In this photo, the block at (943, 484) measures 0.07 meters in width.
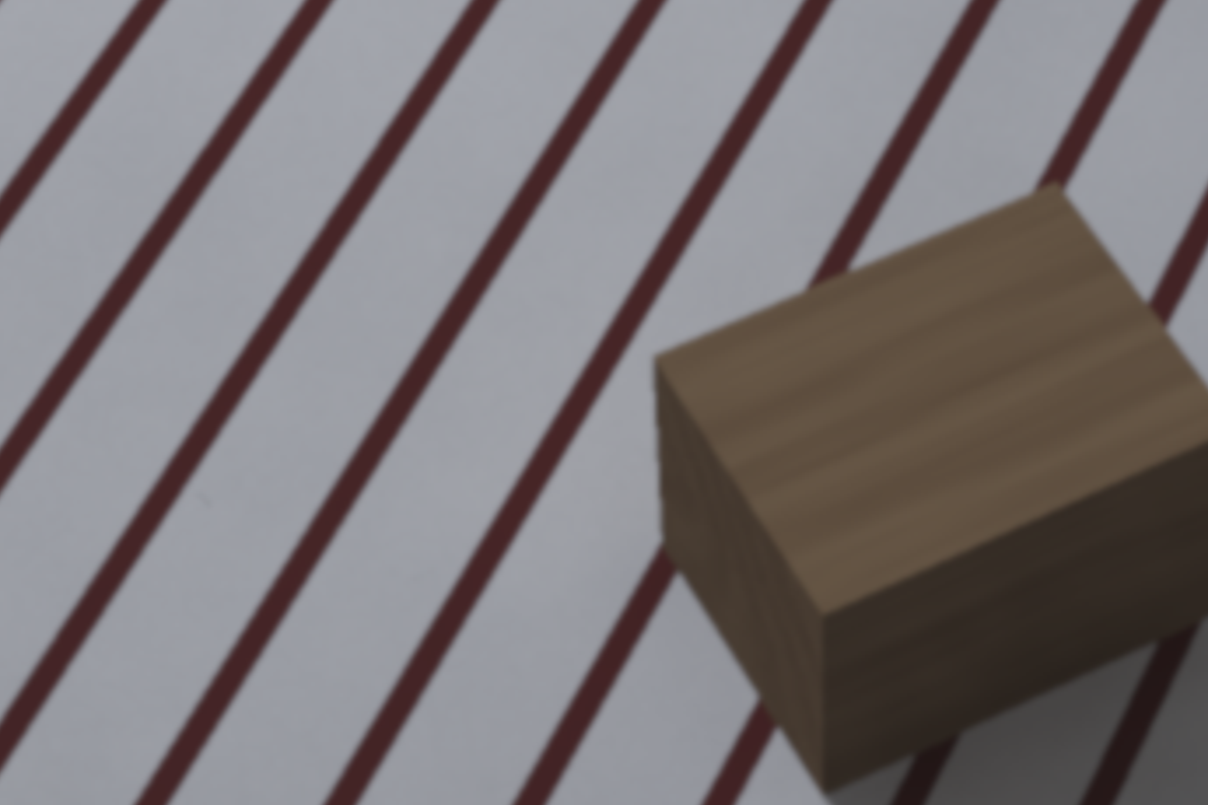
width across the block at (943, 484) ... 0.07 meters
